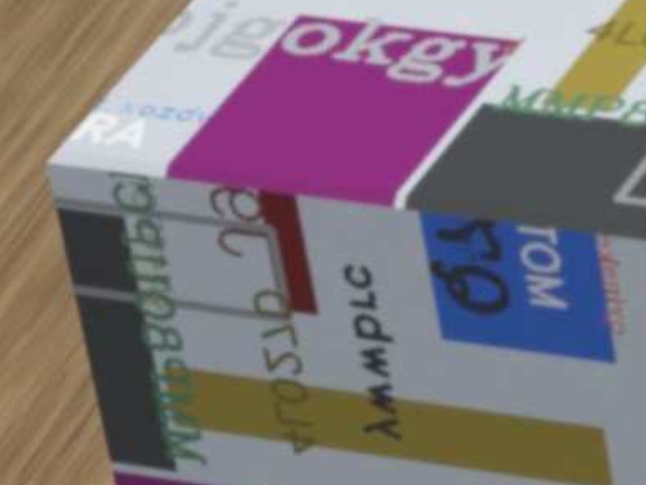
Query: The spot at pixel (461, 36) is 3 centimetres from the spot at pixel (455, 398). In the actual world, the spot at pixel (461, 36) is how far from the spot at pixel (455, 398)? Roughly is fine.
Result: You said it's 3 centimetres.
